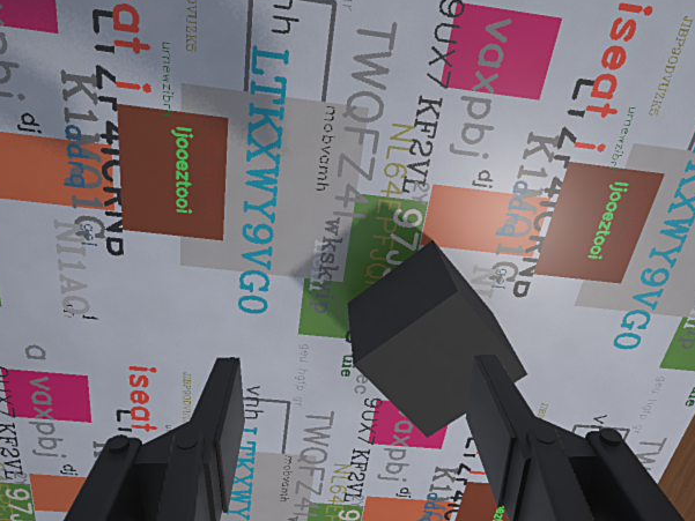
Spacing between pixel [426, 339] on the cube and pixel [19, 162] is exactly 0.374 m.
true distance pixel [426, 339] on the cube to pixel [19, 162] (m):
0.374
